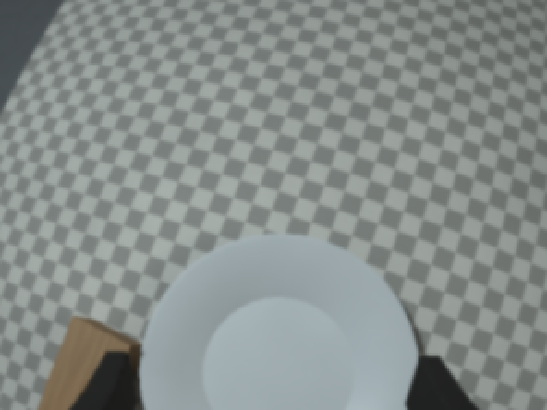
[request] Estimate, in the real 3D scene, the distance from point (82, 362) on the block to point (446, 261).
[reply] about 205mm
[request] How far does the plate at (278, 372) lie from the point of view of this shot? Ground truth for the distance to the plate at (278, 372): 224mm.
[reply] 224mm
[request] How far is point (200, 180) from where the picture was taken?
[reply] about 266mm
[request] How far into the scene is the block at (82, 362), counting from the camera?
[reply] about 215mm
